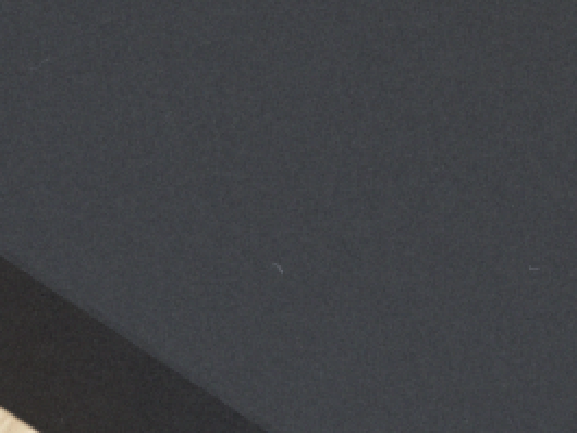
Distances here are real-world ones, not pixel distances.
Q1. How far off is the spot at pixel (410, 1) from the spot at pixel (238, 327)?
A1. approximately 69 millimeters

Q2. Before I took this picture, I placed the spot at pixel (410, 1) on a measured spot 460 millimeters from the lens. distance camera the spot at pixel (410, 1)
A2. 460 millimeters

